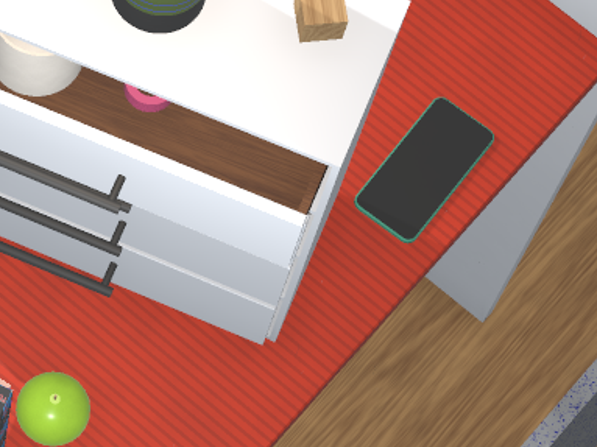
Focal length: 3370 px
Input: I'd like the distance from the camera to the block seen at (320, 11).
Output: 3.02 m
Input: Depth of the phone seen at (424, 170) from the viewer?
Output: 3.53 m
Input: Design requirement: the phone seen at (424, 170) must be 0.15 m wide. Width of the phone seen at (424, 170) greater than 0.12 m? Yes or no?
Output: No
